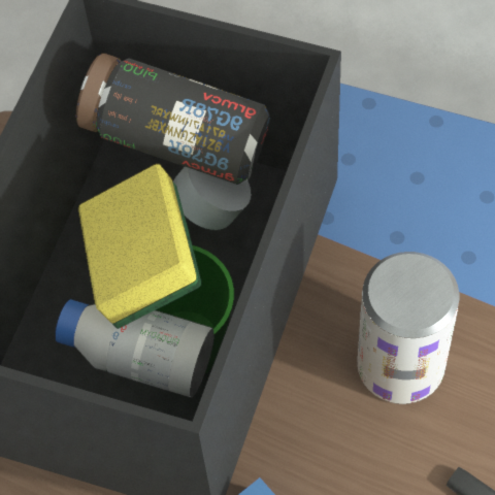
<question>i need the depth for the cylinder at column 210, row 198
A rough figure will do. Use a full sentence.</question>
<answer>Seen from the camera, the cylinder at column 210, row 198 lies at a depth of 97 cm.</answer>
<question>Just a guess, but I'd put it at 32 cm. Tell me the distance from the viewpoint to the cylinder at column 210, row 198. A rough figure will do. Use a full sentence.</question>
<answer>The range from the camera to the cylinder at column 210, row 198 is 97 cm.</answer>
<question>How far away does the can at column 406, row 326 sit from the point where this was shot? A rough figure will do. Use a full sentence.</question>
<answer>The range from the camera to the can at column 406, row 326 is 90 cm.</answer>
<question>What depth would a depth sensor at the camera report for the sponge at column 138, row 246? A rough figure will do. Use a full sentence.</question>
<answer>The camera is separated from the sponge at column 138, row 246 by 88 cm.</answer>
